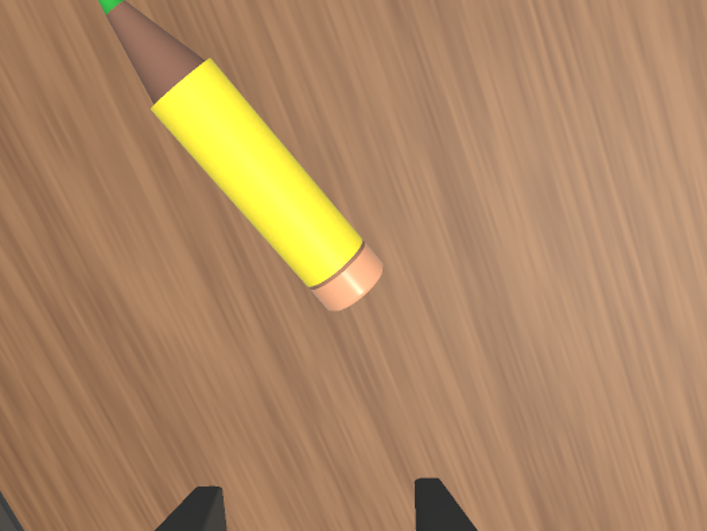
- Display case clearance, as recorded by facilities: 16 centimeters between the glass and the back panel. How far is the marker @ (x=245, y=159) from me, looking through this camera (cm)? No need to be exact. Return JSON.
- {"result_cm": 17}
